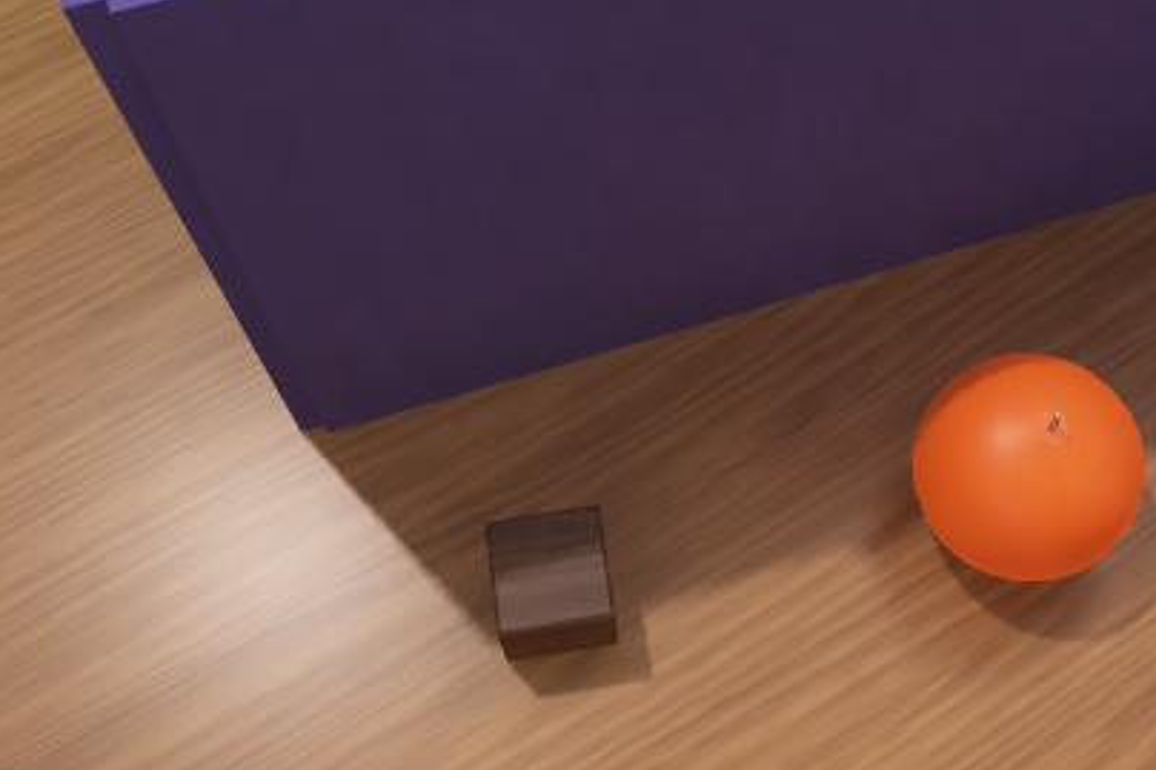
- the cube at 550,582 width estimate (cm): 3.5
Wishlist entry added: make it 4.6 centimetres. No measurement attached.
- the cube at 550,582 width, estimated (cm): 3.5
